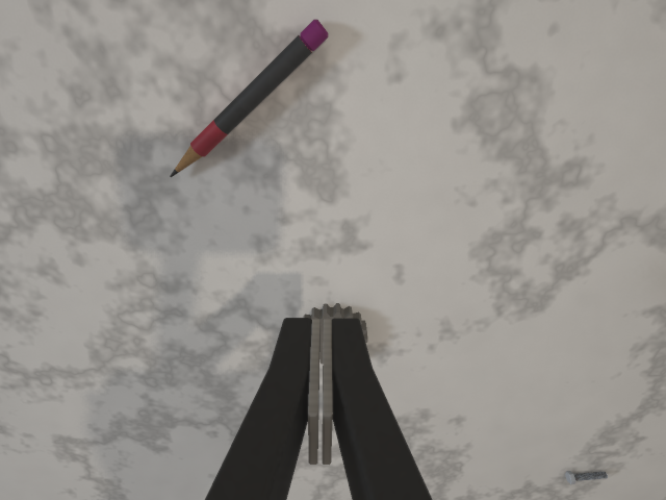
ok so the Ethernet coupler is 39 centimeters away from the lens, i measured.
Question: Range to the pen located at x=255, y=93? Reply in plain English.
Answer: The range from the camera to the pen located at x=255, y=93 is 16 centimeters.

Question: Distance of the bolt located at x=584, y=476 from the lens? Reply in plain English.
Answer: Measured from the camera, the bolt located at x=584, y=476 is 30 centimeters away.

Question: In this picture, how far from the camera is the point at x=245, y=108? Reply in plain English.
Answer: Along the camera's viewing axis, the point at x=245, y=108 is 16 centimeters out.

